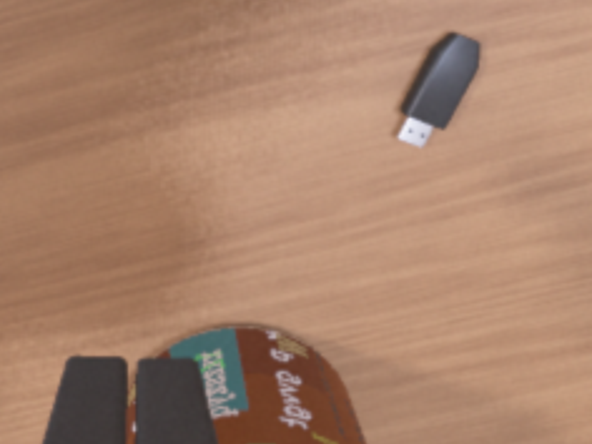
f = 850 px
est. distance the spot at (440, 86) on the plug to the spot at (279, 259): 7 cm
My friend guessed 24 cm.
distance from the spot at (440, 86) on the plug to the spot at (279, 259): 7 cm
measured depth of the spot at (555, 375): 29 cm
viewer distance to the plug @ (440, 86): 24 cm
